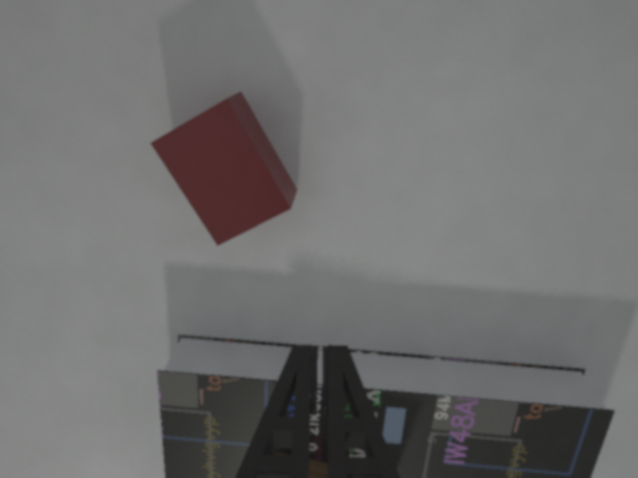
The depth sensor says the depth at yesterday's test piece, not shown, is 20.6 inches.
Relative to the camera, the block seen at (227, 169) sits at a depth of 7.5 inches.
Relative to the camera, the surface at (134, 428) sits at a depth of 10.9 inches.
